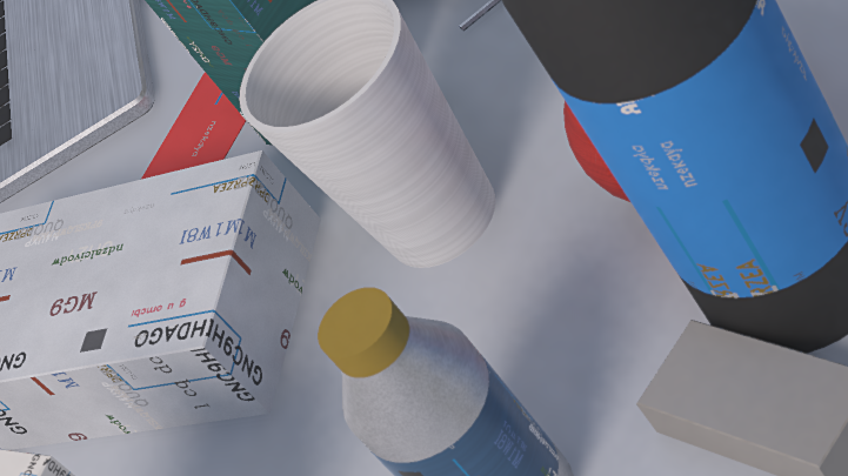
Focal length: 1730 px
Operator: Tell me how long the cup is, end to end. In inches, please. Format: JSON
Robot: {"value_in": 5}
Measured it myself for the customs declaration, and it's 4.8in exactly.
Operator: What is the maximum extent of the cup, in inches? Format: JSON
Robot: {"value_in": 4.8}
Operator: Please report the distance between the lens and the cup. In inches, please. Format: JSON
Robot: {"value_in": 27}
